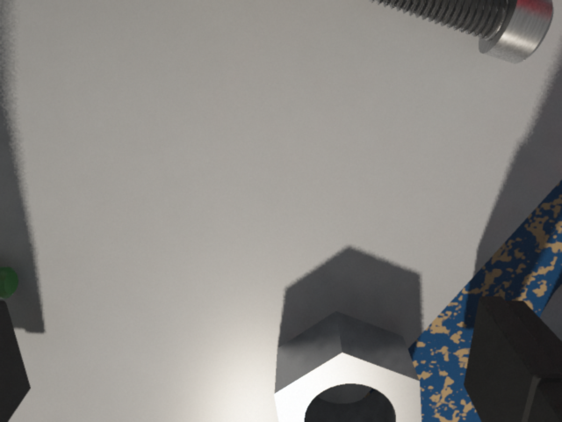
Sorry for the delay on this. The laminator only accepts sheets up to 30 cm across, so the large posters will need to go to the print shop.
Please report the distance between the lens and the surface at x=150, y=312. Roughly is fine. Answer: ~12 cm
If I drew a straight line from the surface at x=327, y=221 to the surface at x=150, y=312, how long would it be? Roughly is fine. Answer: ~5 cm
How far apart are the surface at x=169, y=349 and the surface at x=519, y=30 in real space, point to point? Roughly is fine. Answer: ~11 cm
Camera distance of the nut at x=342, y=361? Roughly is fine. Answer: ~10 cm
